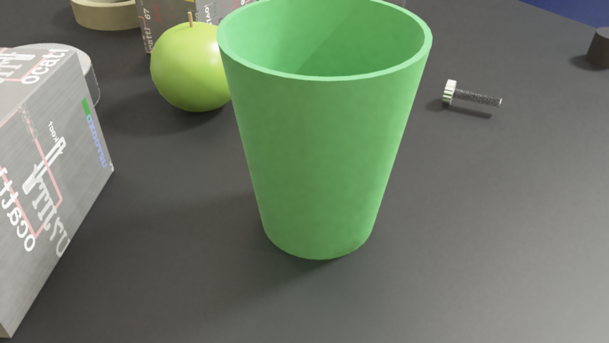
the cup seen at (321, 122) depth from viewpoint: 18.3 cm.
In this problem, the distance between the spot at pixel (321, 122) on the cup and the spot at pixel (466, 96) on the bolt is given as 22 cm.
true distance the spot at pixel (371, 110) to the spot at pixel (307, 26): 8.5 cm.
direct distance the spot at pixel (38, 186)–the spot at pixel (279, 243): 12.2 cm.
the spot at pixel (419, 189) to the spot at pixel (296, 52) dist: 11.5 cm.
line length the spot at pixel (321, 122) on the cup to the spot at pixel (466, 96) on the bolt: 22 cm.
